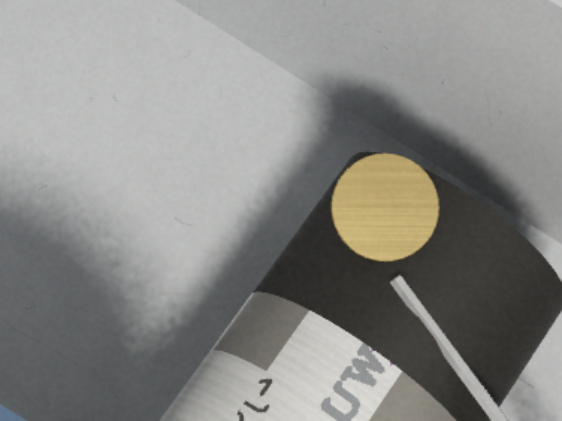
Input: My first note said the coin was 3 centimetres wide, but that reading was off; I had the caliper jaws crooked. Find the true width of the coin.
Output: About 2 centimetres across.
